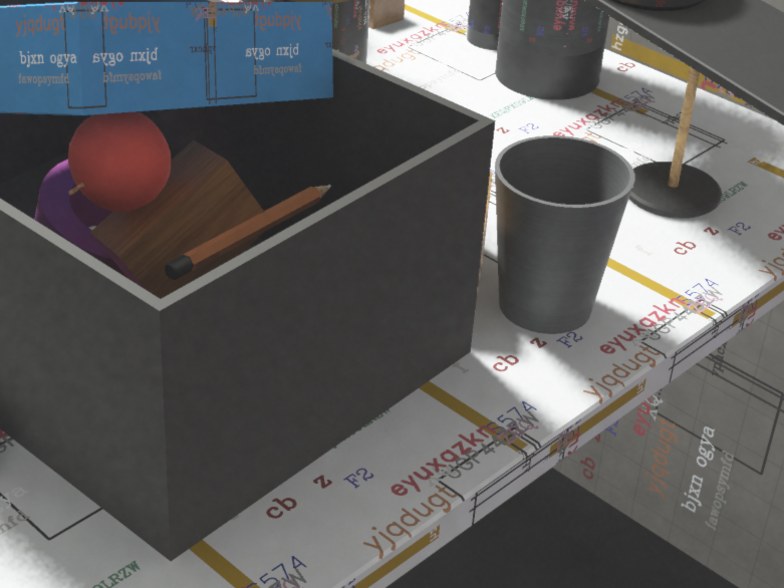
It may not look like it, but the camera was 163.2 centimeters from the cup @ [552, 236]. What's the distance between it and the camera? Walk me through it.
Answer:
Depth ~ 163.2 cm (as stated)
There's nothing to calculate: the depth is 163.2 cm.
